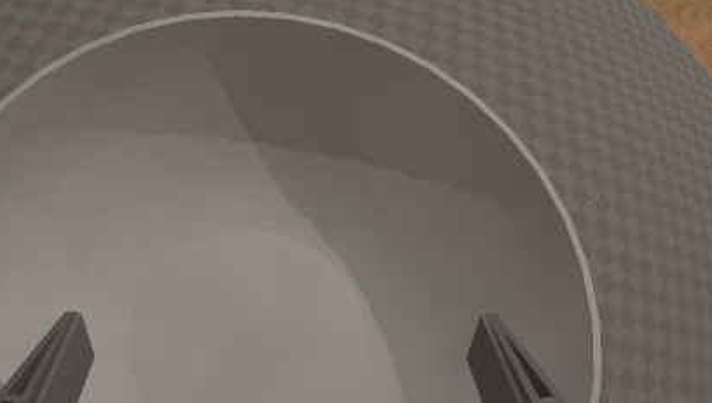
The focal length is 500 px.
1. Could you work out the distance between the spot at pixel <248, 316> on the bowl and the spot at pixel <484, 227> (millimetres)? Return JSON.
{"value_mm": 86}
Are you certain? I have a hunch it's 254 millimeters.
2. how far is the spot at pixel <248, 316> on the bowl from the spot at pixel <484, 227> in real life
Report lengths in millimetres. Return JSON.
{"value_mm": 86}
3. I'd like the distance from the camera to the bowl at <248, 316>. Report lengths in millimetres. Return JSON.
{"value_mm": 162}
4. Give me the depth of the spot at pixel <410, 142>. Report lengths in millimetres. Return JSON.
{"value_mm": 178}
